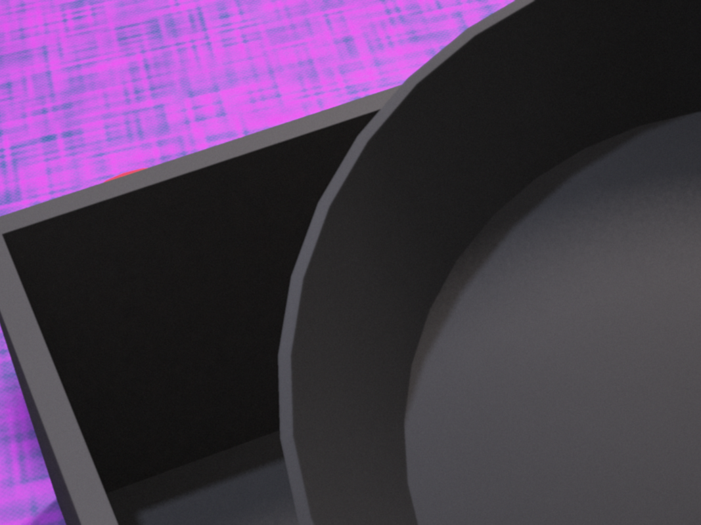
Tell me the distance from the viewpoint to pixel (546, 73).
48.4 centimetres
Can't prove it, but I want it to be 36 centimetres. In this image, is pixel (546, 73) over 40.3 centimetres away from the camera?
yes
